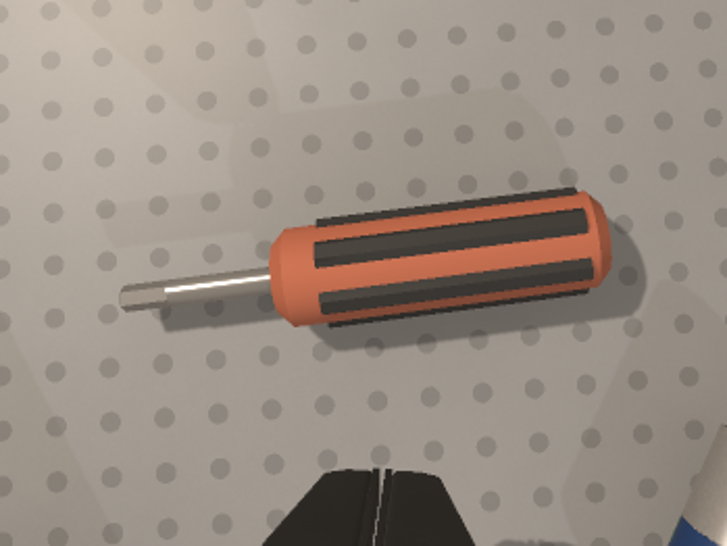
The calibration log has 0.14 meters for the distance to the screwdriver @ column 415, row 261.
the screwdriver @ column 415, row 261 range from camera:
0.14 meters.
